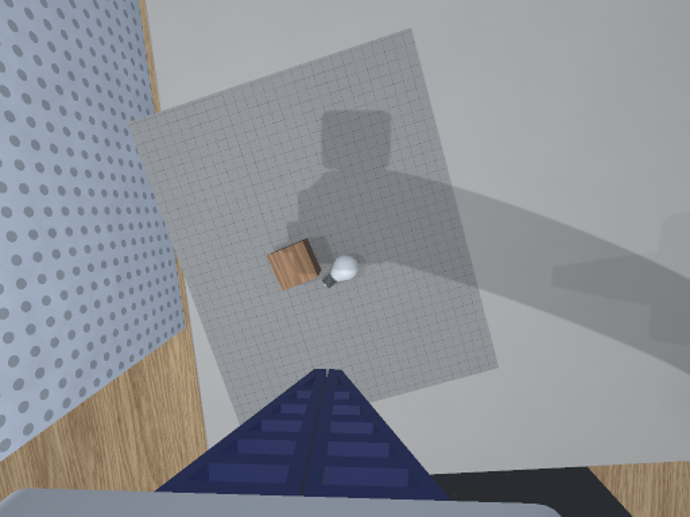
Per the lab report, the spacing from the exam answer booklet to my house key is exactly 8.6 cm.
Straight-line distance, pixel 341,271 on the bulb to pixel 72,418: 125.5 cm.
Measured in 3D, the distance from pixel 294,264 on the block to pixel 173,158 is 16.9 cm.
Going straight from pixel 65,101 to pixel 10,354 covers 46.4 cm.
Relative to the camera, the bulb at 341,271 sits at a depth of 34.9 cm.
